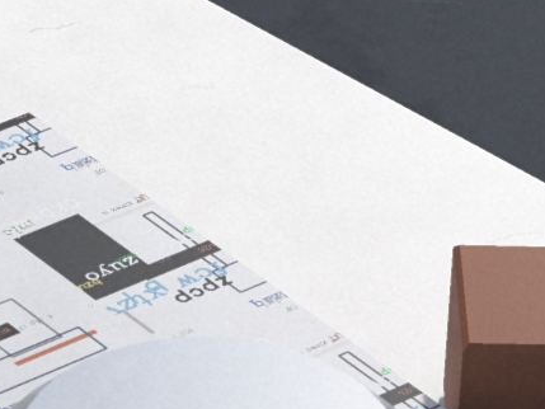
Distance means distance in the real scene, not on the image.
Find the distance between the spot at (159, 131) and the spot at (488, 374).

12.5 cm

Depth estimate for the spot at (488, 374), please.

77.7 cm

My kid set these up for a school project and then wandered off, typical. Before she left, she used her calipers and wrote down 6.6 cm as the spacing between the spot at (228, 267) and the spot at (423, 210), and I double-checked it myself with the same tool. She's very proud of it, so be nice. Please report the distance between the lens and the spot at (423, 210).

91 cm

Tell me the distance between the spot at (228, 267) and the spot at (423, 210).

6.6 cm

